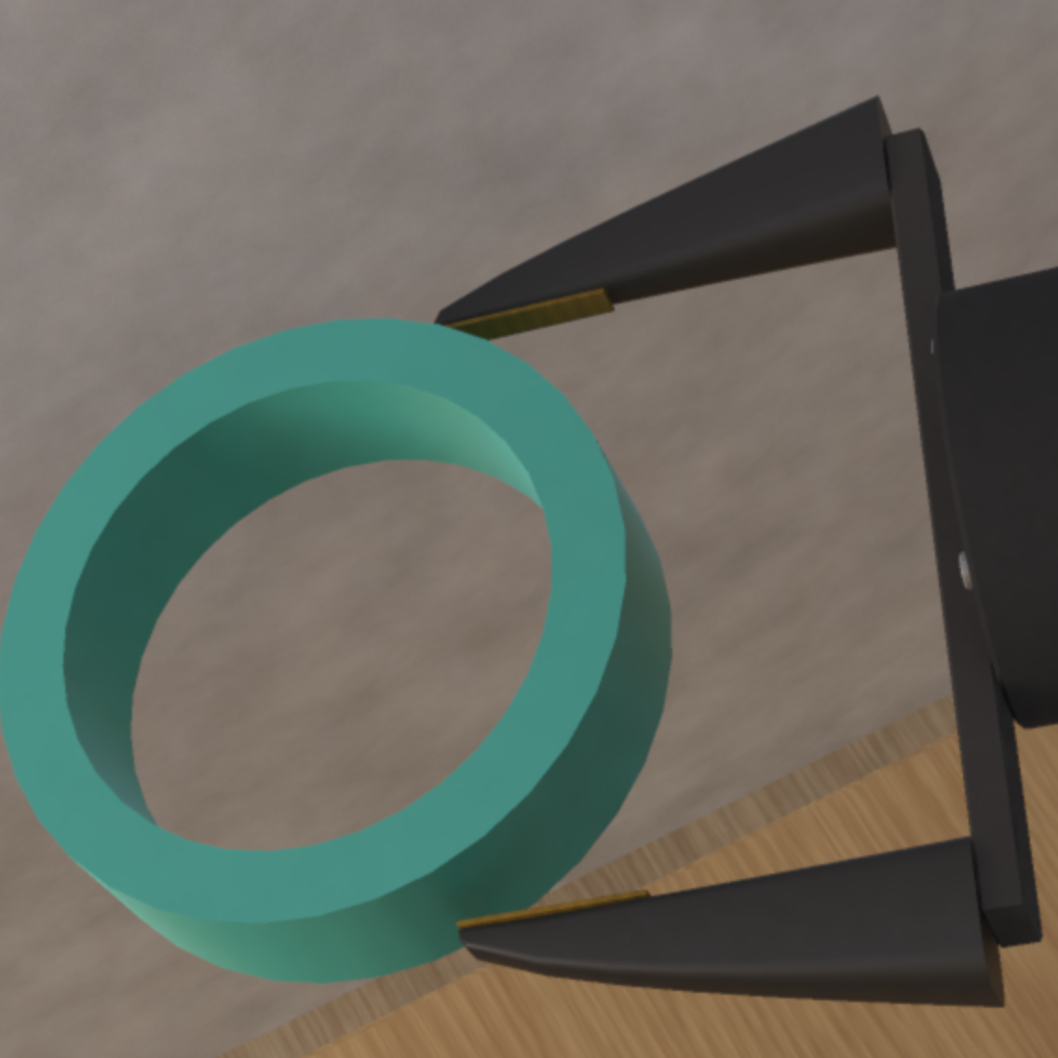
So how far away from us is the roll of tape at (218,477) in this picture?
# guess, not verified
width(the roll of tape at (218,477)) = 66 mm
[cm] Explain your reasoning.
Physical size ≈ 9.6 cm
Edge pixels: (45, 827), (619, 483)
Size in the image = √((619 − 45)² + (827 − 483)²) = 669 px
Focal length ≈ 2990 px
Distance from the camera = focal length × physical size ÷ size in the image = 2990 × 9.6 ÷ 669 = 42.9 cm
